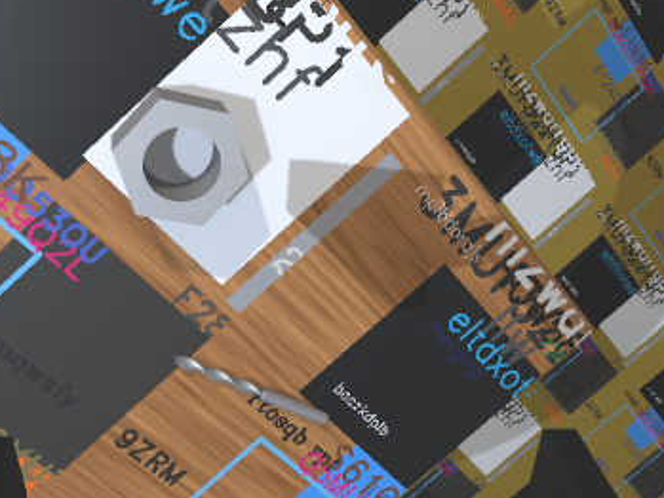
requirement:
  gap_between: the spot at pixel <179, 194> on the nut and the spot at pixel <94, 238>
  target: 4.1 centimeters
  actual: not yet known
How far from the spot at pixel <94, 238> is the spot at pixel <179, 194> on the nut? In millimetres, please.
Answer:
37
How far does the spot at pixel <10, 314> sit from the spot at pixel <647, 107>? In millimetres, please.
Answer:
1000
